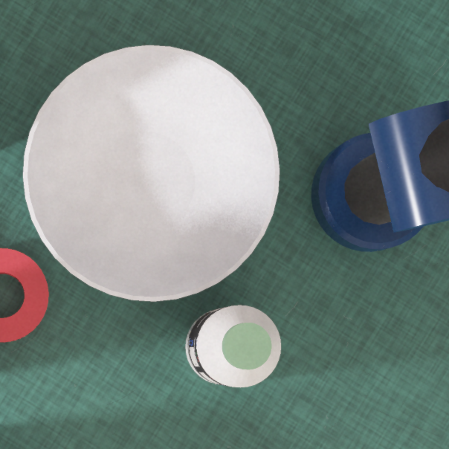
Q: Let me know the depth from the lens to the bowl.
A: ~108.1 cm
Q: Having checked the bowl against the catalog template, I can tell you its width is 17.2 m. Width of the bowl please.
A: I think there's been a mix-up: it looks like 17.2 cm, not 17.2 m.
